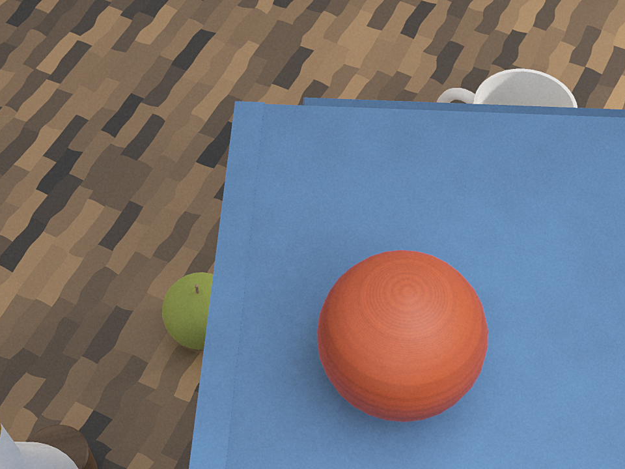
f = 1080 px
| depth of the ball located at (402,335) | 0.33 metres |
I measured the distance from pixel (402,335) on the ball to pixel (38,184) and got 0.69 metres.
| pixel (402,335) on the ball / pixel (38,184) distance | 0.69 metres |
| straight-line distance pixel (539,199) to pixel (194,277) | 0.457 metres |
